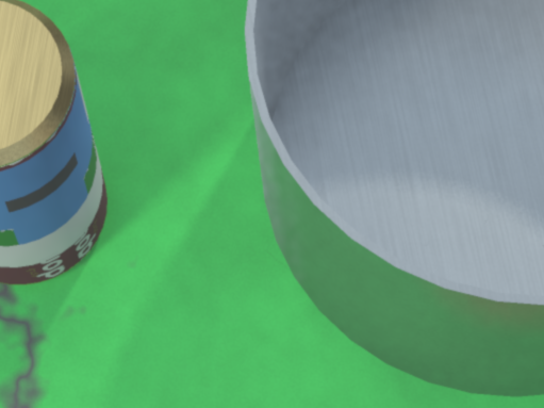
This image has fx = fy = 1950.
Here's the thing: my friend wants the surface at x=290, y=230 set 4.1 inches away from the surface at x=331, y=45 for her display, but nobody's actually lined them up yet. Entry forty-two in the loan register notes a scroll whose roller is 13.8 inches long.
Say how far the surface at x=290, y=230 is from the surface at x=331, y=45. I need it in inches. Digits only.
4.4

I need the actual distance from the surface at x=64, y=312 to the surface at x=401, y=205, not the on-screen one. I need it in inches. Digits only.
5.4

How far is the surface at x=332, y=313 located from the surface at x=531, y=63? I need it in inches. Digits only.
5.4

